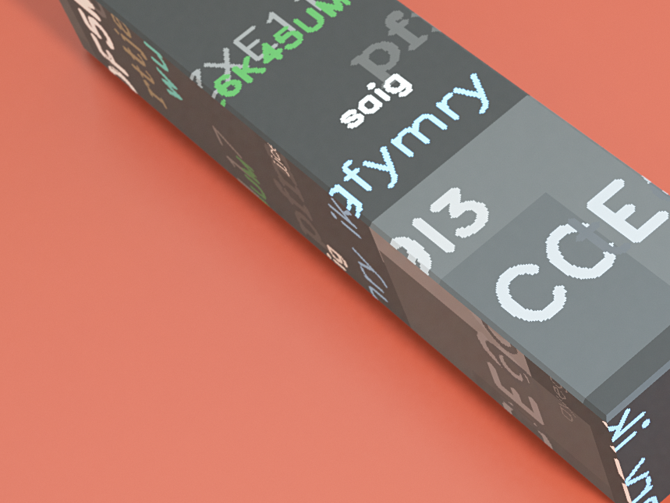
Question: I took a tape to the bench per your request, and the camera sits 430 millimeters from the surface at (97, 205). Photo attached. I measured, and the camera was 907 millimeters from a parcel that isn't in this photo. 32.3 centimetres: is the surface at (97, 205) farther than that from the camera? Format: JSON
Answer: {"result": true}

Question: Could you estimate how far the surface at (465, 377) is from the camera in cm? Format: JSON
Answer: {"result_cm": 38.3}

